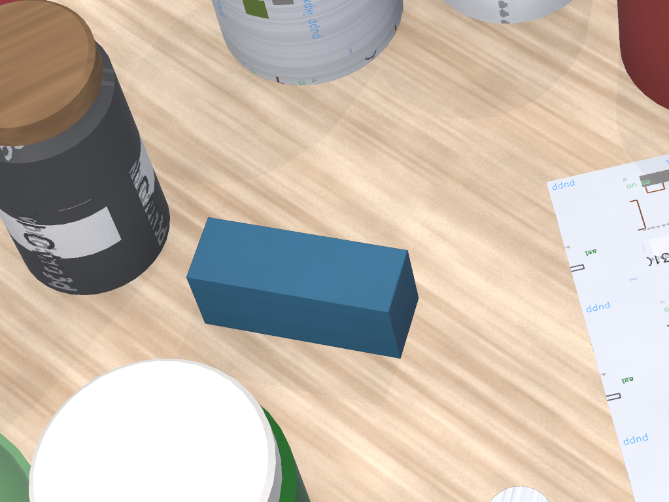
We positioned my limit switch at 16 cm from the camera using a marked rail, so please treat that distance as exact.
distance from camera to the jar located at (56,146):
72.9 cm
